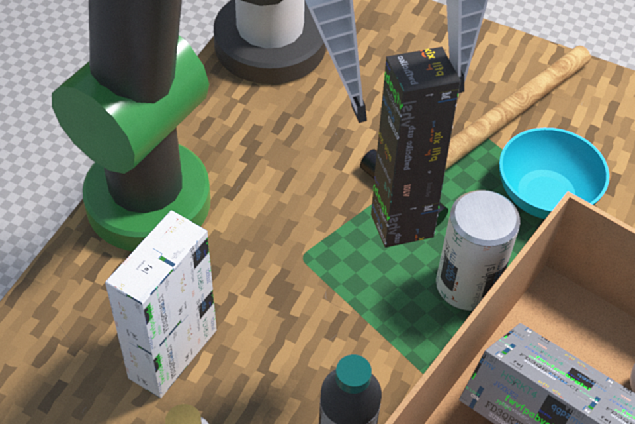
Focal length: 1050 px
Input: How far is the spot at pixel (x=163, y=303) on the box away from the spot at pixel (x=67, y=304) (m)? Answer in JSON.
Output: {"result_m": 0.2}
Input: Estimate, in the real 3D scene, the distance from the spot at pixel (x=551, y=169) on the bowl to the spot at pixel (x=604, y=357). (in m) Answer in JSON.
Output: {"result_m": 0.238}
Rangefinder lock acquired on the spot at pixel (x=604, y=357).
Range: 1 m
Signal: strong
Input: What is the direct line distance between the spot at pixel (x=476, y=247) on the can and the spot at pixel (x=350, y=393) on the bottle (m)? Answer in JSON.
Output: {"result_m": 0.188}
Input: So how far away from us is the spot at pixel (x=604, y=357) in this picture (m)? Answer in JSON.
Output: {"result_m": 1}
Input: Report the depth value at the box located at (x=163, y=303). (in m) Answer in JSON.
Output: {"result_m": 0.87}
